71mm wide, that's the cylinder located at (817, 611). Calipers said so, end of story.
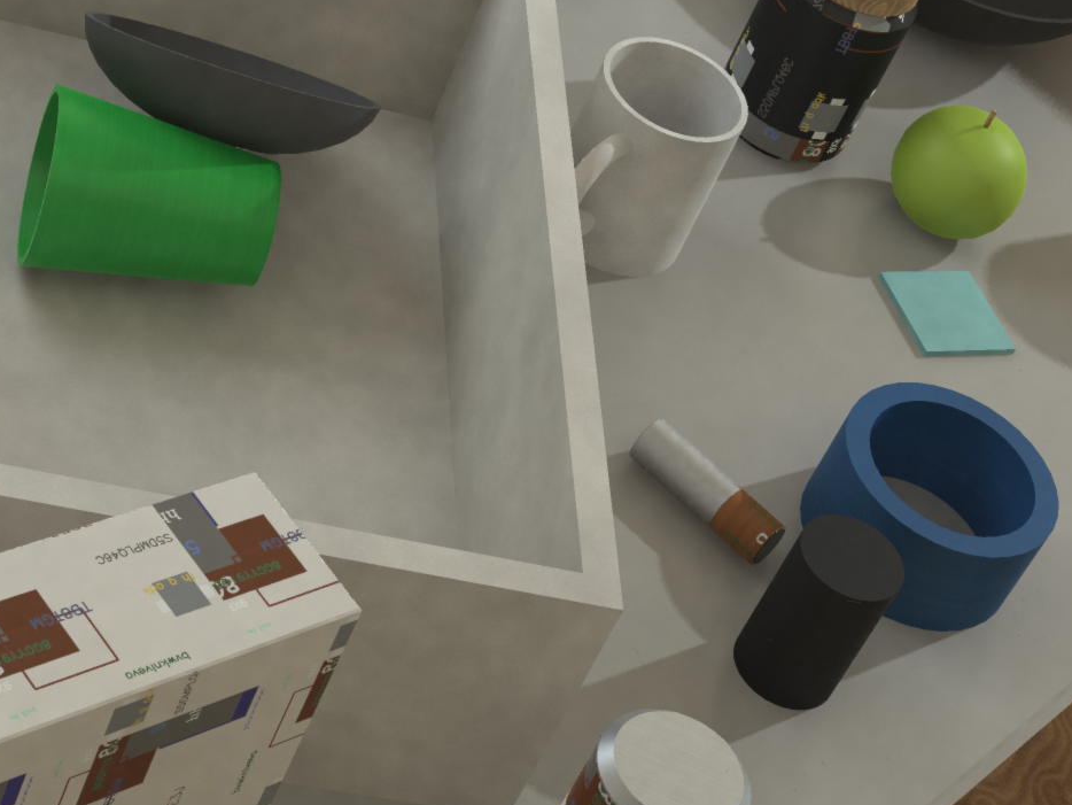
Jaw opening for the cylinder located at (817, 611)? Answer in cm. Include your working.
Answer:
Actual size = 7.1 cm, as given
There's nothing to calculate: the width is 7.1 cm.
